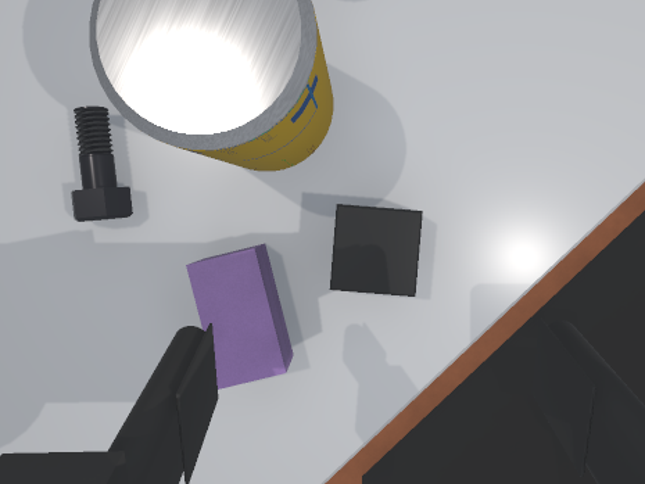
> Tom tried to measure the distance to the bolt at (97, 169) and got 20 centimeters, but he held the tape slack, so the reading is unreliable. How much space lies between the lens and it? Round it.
27 centimeters
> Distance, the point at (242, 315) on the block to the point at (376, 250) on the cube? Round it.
7 centimeters
